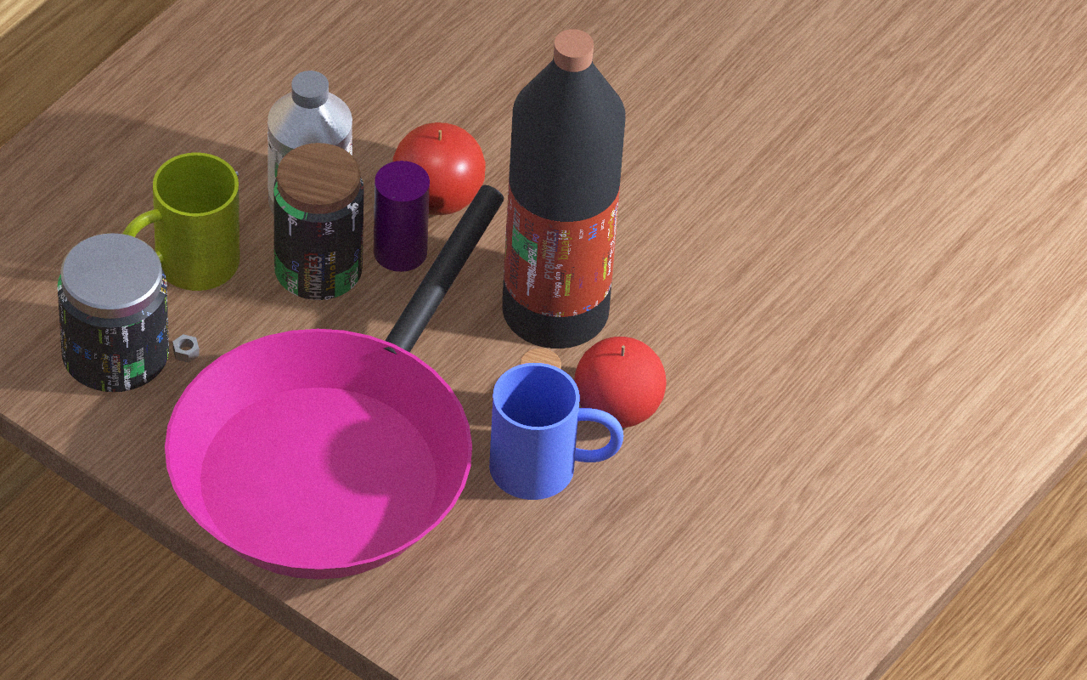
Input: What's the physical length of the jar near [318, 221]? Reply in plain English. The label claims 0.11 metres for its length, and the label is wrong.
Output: The true length of the jar near [318, 221], not its pixel size, is 0.13 metres.
